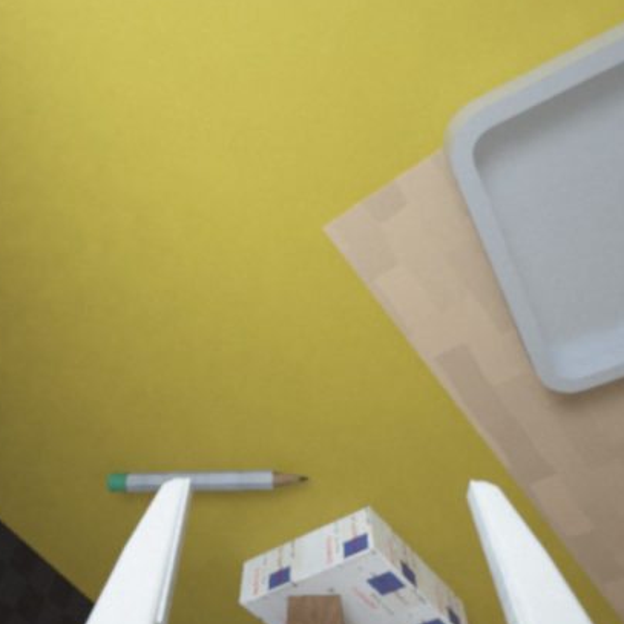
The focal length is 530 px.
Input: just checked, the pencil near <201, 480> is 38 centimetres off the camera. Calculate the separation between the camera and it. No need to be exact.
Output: 38 centimetres
